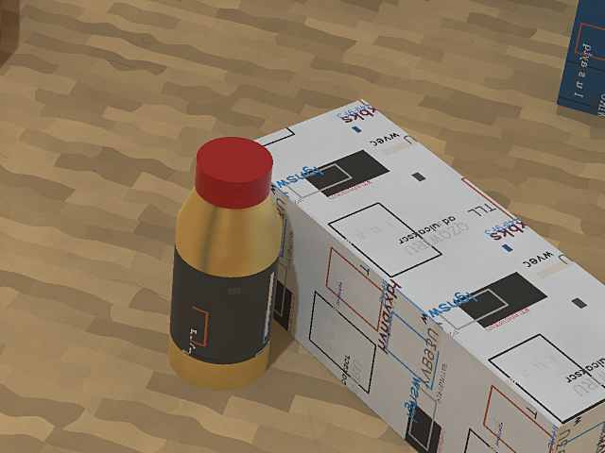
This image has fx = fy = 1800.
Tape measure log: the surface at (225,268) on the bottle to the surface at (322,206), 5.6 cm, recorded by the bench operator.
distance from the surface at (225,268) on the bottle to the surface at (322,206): 5.6 cm
